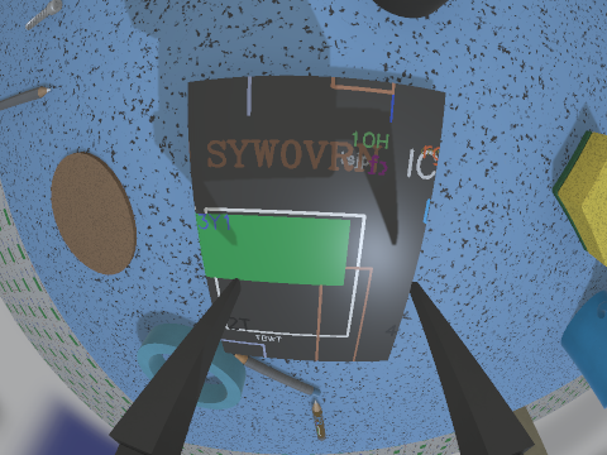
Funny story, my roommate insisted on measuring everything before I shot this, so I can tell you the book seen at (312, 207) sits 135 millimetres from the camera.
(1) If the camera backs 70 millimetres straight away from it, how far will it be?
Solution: That comes to 205 millimetres.
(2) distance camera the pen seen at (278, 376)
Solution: The camera sees the pen seen at (278, 376) at a depth of 204 millimetres.
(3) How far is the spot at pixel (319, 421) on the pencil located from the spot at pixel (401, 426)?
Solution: A string stretched from the spot at pixel (319, 421) on the pencil to the spot at pixel (401, 426) would measure 119 millimetres.
